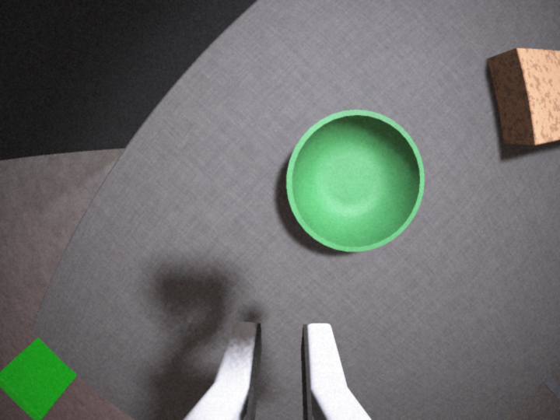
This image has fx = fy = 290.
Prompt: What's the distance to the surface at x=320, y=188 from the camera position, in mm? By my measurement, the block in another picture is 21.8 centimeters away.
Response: 182 millimeters

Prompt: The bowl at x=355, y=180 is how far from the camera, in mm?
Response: 180 millimeters

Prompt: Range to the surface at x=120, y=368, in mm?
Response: 230 millimeters

